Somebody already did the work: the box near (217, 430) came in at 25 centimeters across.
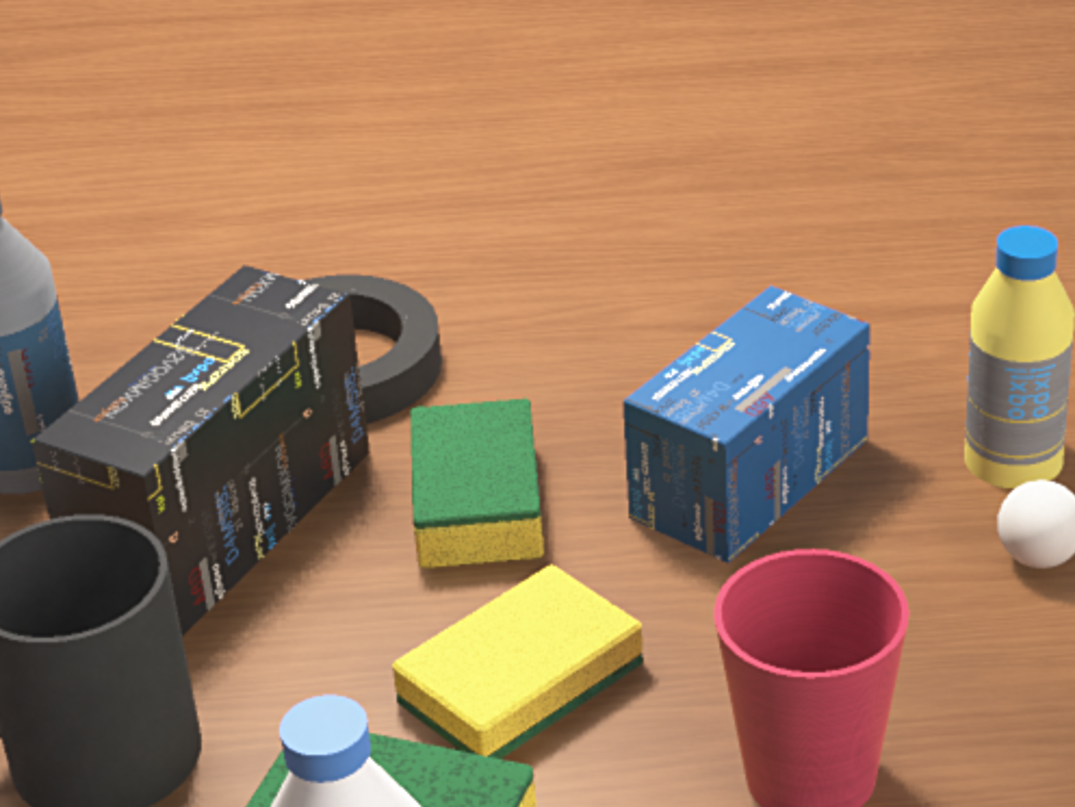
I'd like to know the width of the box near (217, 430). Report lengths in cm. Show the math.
Physical size = 25.0 cm (as stated)
No estimate is needed, so the answer is 25.0 cm.
